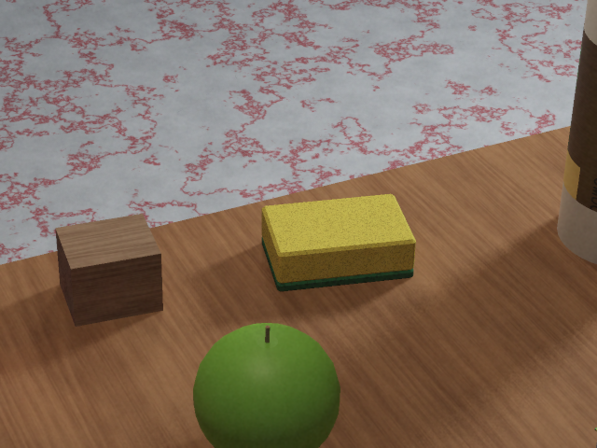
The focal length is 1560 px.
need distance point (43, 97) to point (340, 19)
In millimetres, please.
640 mm.
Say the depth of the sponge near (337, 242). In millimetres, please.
1010 mm.
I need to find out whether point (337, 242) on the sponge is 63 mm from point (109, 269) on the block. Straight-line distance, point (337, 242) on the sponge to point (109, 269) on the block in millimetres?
150 mm.
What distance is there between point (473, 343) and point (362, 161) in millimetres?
1674 mm.
